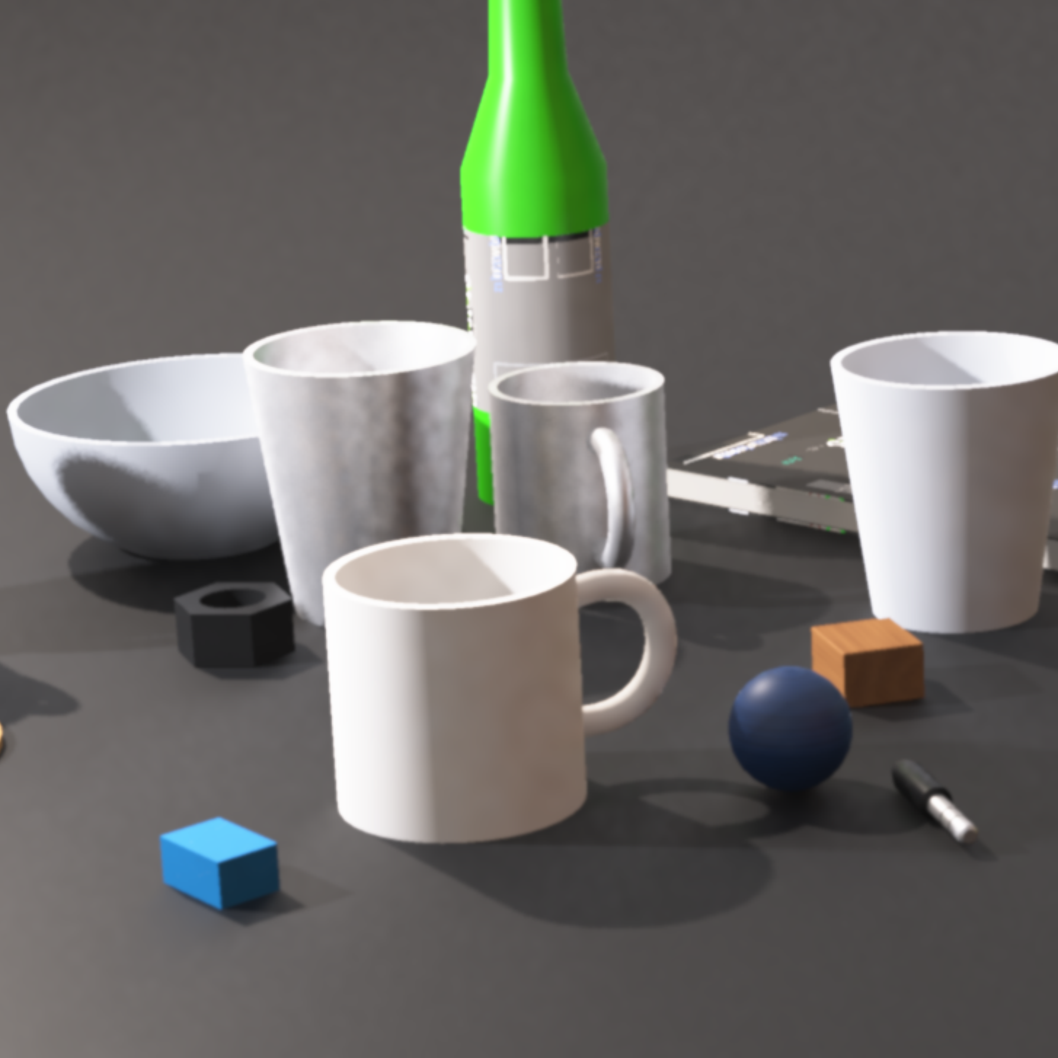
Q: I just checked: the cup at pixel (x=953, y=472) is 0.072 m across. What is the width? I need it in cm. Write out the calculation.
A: Actual size ≈ 7.2 cm (as stated)
No estimate is needed, so the answer is 7.2 cm.
